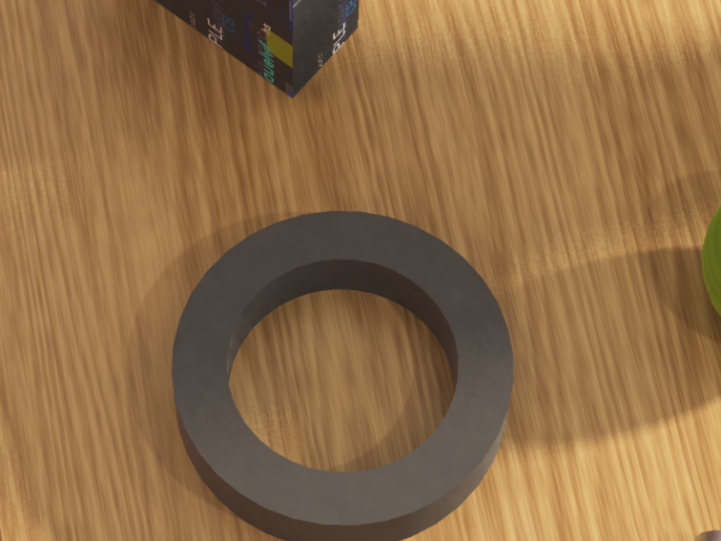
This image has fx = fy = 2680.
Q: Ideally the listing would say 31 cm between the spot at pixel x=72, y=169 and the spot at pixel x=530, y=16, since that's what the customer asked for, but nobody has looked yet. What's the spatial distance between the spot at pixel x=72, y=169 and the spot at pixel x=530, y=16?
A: 17.4 cm
